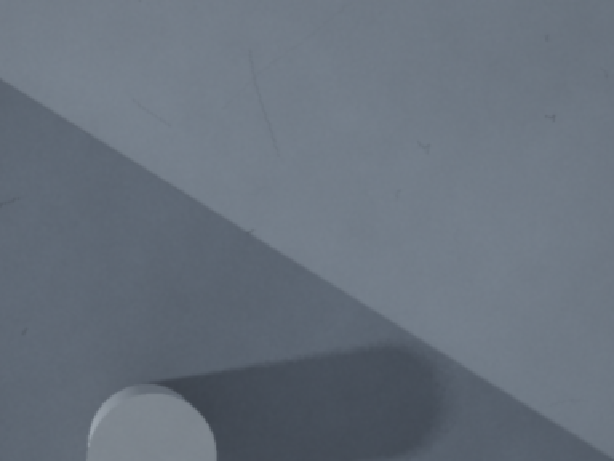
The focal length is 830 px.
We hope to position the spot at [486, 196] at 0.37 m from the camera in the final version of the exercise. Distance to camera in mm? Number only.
207

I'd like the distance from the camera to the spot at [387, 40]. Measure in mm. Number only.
205

